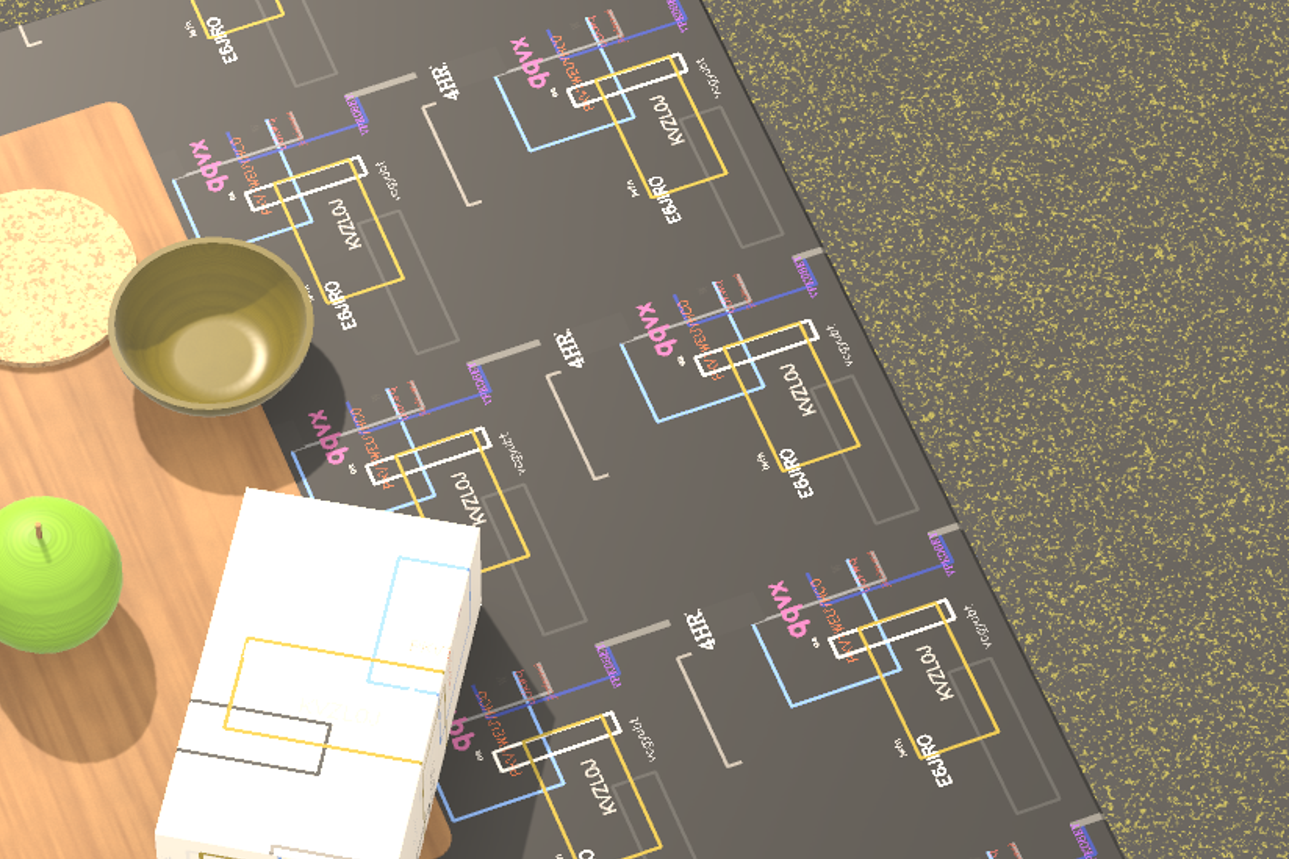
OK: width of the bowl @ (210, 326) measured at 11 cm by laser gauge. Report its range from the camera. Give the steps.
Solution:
Physical span: about 11.0 cm (from the question)
Edges: (142, 393), (278, 257)
Span in pixels = sqrt((278 - 142)^2 + (393 - 257)^2) = 192 px
Focal length: about 7520 px
Depth = focal length * physical span / span in pixels = 7520 * 11.0 / 192 = 430.8 cm
